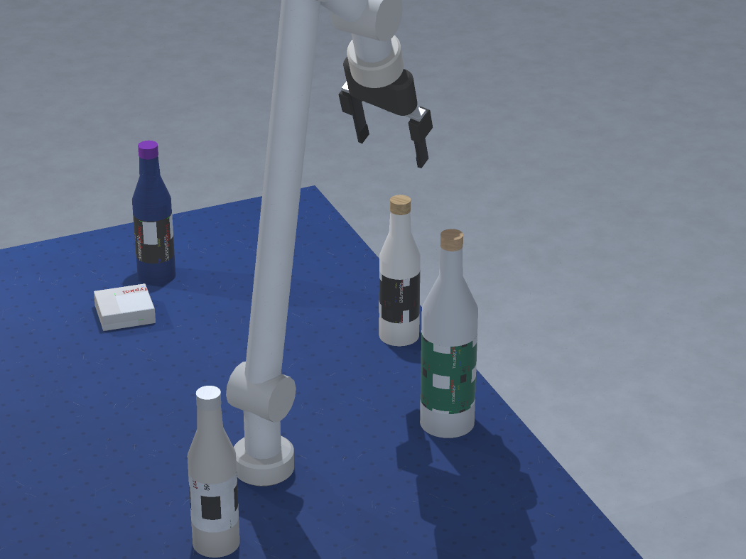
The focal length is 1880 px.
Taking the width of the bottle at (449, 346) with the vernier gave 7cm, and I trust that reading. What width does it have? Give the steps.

Actual span ≈ 7.0 cm (from the question)
There's nothing to calculate: the width is 7.0 cm.
